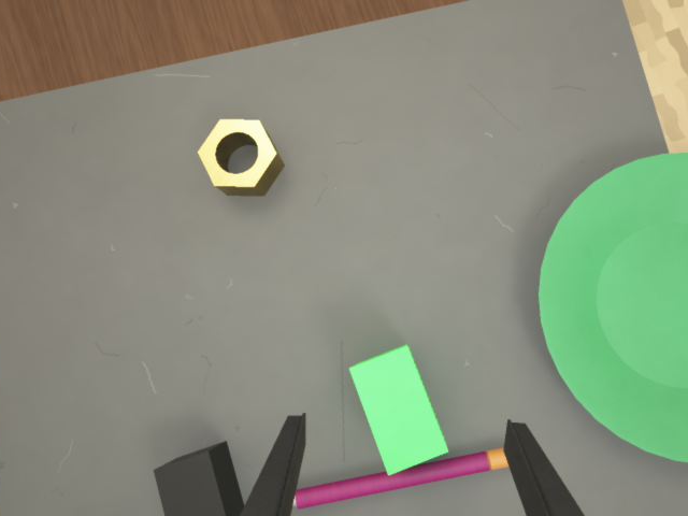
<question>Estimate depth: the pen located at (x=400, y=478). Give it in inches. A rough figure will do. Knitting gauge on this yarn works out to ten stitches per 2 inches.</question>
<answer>Roughly 10 inches</answer>
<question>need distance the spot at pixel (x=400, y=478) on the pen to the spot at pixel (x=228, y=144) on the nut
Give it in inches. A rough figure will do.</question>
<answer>Roughly 8 inches</answer>
